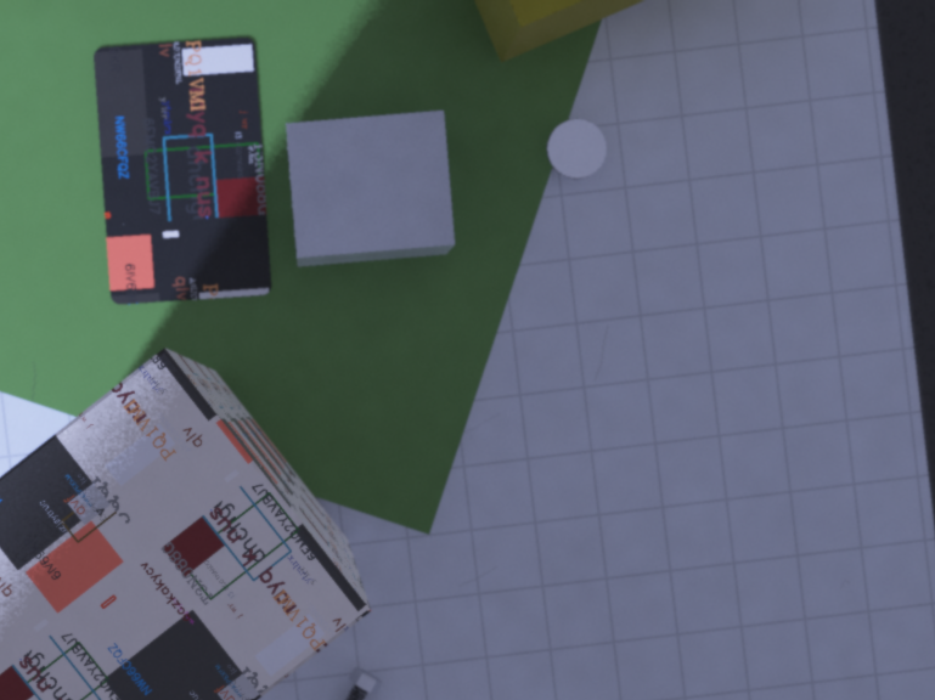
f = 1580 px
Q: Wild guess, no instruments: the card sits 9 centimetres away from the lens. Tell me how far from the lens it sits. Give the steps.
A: Real span: about 8.6 cm
Endpoints: (173, 43), (191, 299)
Span in pixels = sqrt((191 - 173)^2 + (299 - 43)^2) = 257 px
Depth = focal length * real span / span in pixels = 1580 * 8.6 / 257 = 52.9 cm
